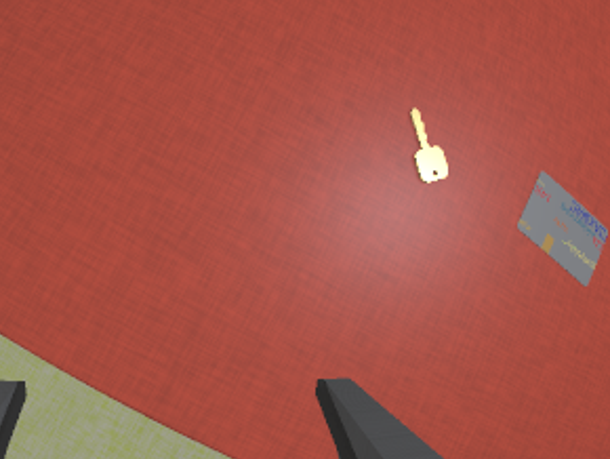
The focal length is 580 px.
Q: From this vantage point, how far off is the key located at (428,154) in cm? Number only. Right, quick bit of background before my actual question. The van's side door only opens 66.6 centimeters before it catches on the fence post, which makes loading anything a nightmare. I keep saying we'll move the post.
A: 41
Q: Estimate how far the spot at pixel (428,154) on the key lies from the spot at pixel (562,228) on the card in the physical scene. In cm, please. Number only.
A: 13.3
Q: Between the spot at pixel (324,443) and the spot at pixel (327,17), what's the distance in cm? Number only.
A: 29.6
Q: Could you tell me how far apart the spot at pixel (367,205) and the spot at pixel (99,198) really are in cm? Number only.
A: 17.8
